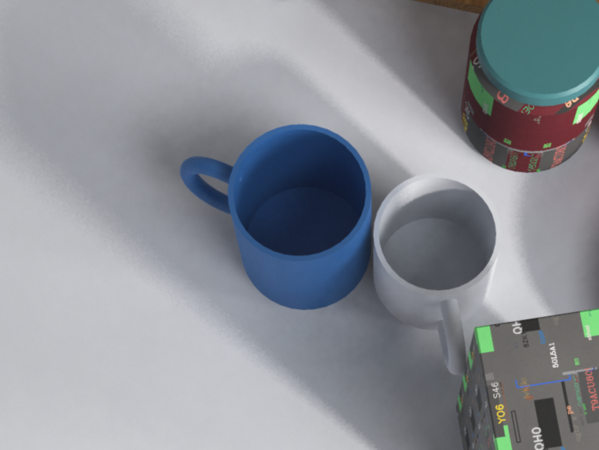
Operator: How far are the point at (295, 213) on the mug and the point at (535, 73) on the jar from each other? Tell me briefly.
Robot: Straight line: 186 mm.
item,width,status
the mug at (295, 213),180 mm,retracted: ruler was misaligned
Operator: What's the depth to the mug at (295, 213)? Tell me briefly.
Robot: About 1110 mm.
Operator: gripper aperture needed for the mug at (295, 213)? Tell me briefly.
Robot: It's about 84 mm across.
